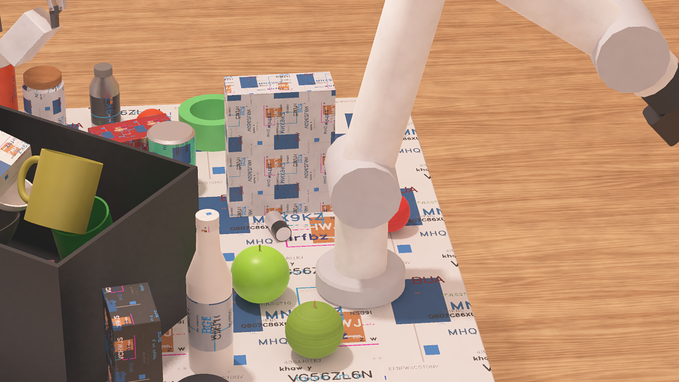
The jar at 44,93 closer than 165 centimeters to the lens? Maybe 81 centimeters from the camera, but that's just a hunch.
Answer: no
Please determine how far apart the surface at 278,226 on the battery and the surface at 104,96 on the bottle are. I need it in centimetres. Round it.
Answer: 44 centimeters
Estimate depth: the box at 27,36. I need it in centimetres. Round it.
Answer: 265 centimeters
